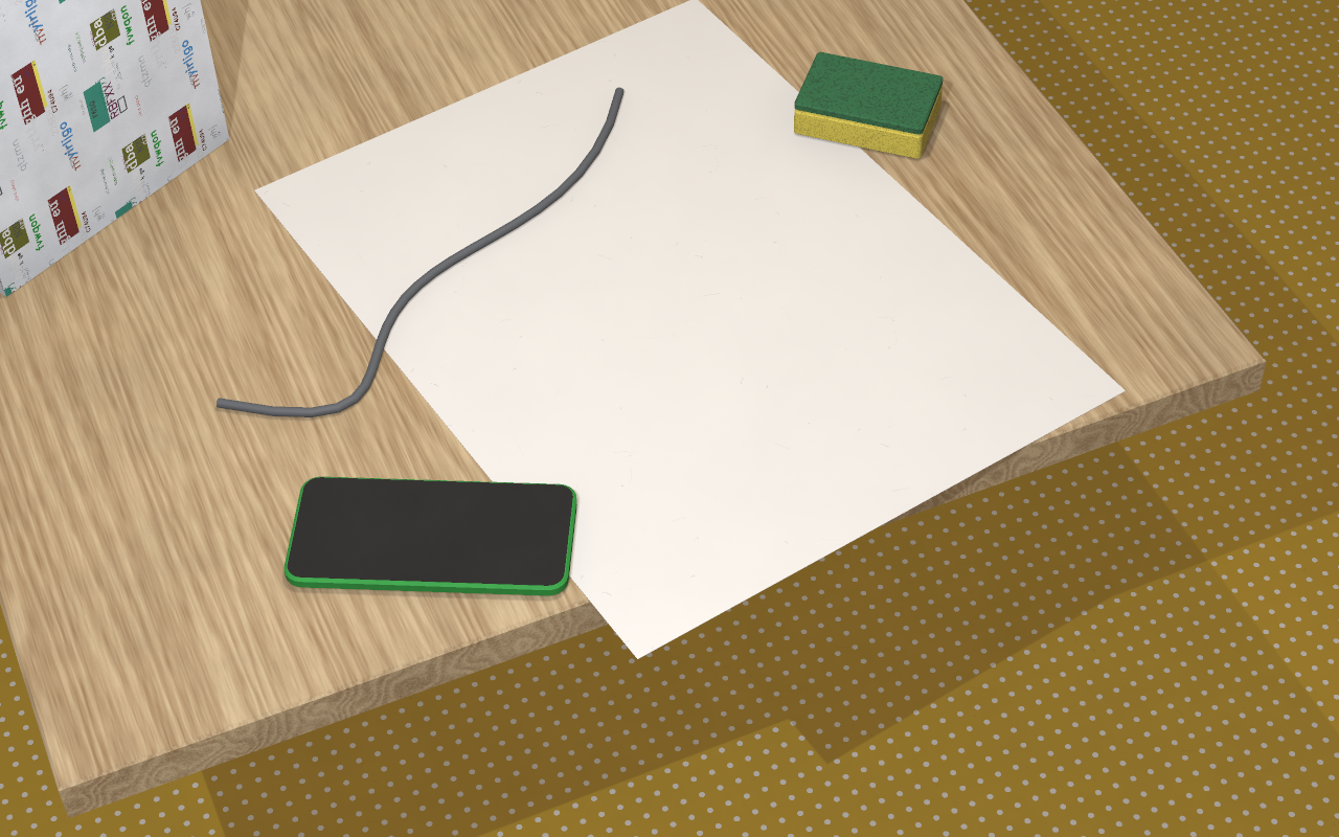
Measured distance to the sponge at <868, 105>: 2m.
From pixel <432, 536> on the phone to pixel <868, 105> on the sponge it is 0.6m.
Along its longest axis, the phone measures 0.2m.
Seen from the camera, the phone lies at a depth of 1.7m.
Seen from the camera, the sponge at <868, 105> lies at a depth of 2m.
